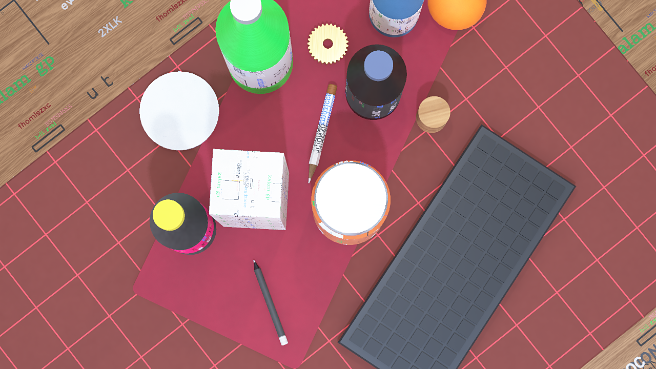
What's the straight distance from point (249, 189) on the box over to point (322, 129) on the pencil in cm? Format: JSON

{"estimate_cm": 22}

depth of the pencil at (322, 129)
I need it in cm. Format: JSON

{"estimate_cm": 164}

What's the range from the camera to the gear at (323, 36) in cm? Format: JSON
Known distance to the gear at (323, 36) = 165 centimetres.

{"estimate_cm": 165}

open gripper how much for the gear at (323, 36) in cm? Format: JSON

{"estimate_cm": 5}

